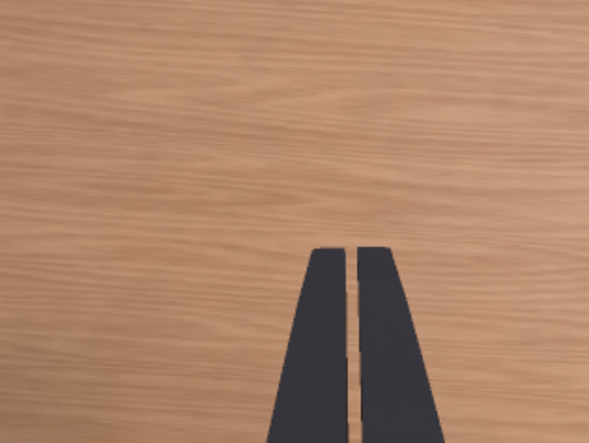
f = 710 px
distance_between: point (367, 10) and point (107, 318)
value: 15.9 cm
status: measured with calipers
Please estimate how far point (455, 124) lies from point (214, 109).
It comes to 9.7 cm.
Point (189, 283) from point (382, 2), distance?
Straight line: 13.6 cm.
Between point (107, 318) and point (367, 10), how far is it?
It comes to 15.9 cm.
